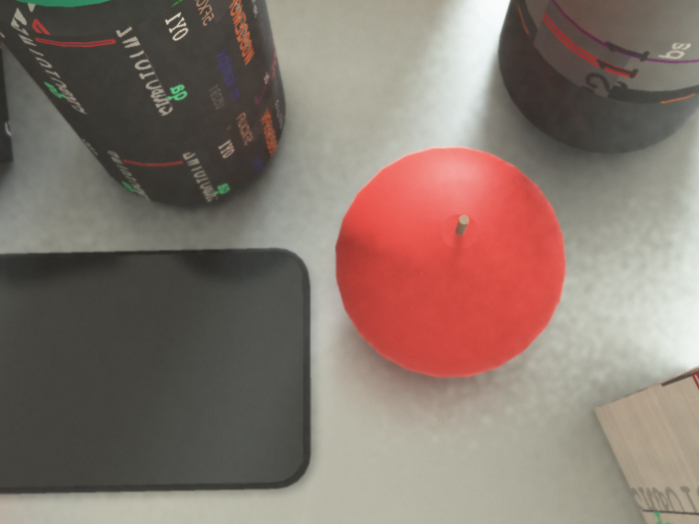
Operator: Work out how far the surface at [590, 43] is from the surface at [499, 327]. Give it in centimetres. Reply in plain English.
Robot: Roughly 8.4cm in a straight line.
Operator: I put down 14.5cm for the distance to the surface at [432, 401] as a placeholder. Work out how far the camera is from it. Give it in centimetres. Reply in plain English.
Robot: I'd estimate 27.9cm.
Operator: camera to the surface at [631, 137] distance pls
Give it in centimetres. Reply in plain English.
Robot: 28.7cm from the camera.
